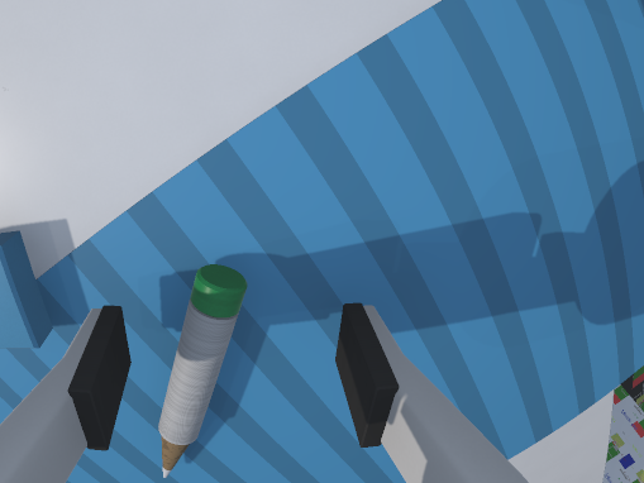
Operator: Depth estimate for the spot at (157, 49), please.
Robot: ~0.116 meters
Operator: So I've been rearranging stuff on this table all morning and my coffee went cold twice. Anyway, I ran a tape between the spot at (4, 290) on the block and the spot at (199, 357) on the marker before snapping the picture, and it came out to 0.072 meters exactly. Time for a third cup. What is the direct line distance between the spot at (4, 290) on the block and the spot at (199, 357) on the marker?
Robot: 0.072 meters
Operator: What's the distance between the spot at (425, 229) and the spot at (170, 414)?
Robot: ~0.115 meters
